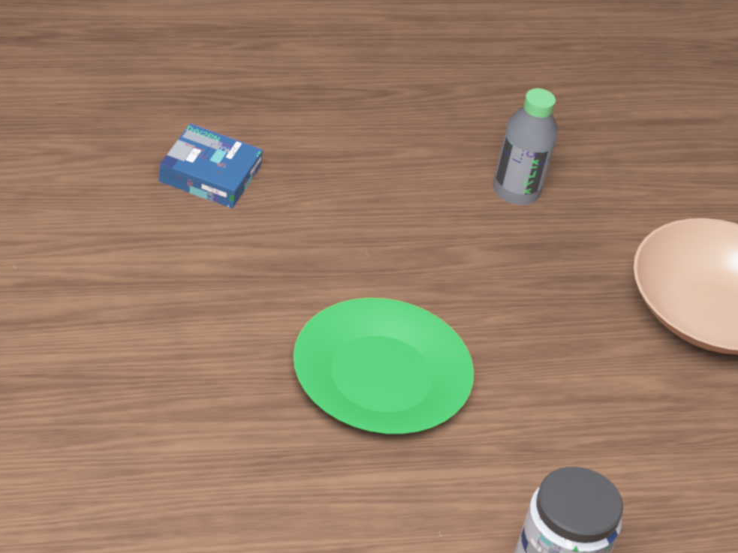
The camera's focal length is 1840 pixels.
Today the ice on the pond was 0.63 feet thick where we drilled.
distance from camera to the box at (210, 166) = 6.2 feet
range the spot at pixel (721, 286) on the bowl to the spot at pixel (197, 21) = 2.2 feet
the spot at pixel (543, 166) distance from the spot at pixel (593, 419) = 1 foot
